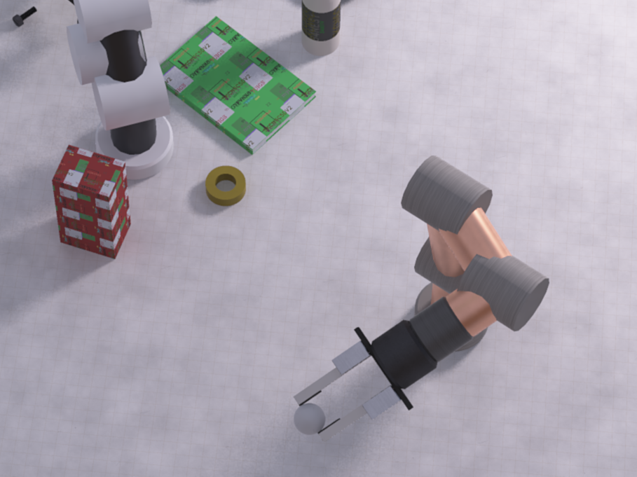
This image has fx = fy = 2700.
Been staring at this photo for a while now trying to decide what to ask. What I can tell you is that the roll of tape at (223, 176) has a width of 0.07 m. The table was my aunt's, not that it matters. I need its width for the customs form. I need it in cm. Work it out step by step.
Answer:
Physical size = 7.0 cm, as given
Answer: 7.0 cm
